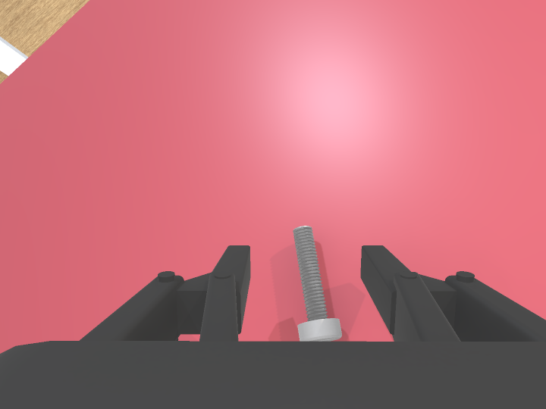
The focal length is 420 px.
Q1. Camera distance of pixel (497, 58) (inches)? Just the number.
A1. 6.7

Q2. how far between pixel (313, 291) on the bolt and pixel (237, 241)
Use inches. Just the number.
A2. 1.8

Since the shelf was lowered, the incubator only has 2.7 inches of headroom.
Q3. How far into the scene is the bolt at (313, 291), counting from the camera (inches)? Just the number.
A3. 6.1

